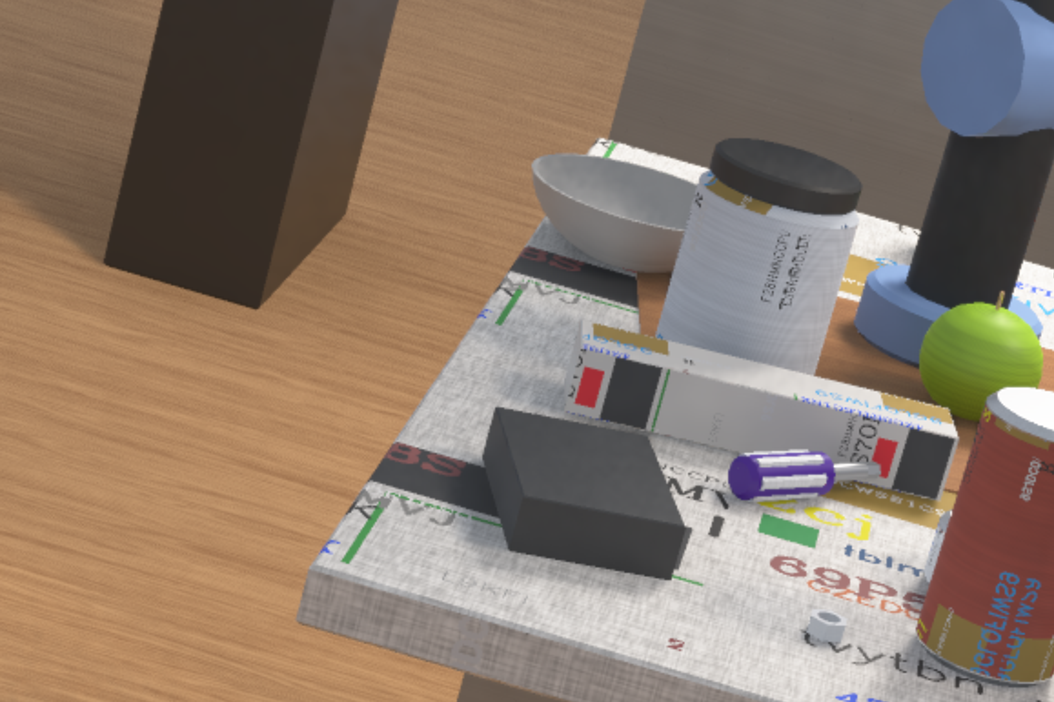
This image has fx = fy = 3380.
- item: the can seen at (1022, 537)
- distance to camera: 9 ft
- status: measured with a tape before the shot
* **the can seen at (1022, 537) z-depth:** 9 ft
